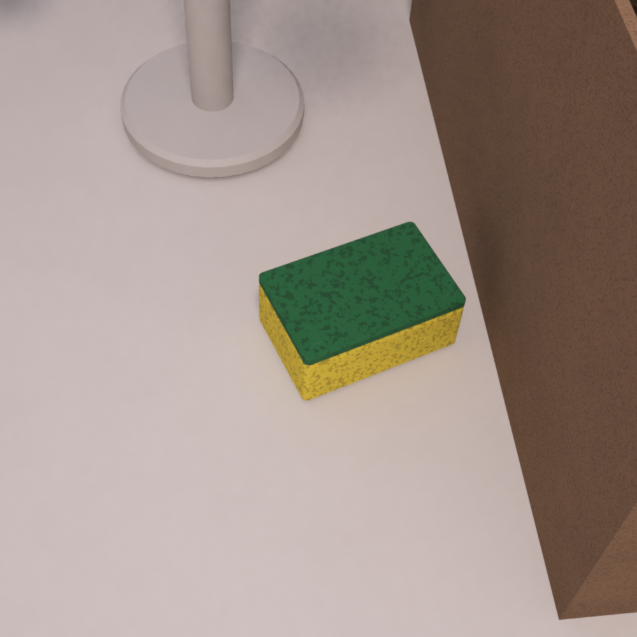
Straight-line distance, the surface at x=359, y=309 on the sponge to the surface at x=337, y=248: 3.8 centimetres.
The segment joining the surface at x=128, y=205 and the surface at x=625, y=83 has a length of 31.3 centimetres.
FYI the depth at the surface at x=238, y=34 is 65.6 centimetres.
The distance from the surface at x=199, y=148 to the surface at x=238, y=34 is 11.8 centimetres.
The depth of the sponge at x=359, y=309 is 48.5 centimetres.
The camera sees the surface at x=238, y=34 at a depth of 65.6 centimetres.
